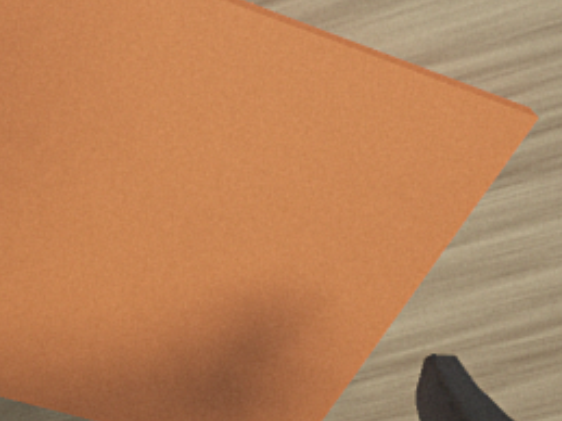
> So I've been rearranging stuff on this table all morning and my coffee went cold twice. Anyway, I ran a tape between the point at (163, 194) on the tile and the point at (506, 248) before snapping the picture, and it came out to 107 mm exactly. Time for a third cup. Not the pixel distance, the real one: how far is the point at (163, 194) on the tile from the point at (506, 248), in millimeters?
107 mm
